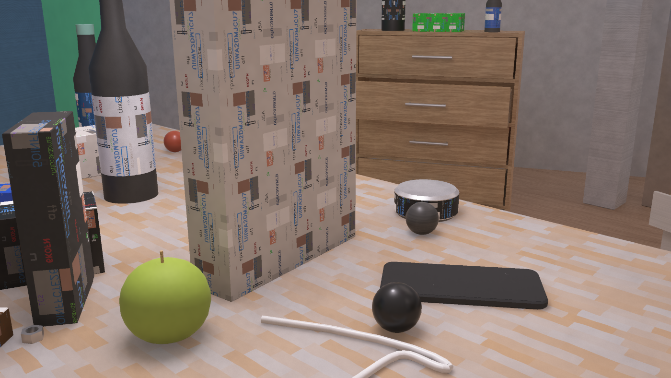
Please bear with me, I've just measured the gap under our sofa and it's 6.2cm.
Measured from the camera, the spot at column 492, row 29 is 221.5cm away.
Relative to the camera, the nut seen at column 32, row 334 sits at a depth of 52.4cm.
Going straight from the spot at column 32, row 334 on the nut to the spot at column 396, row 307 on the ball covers 30.6cm.
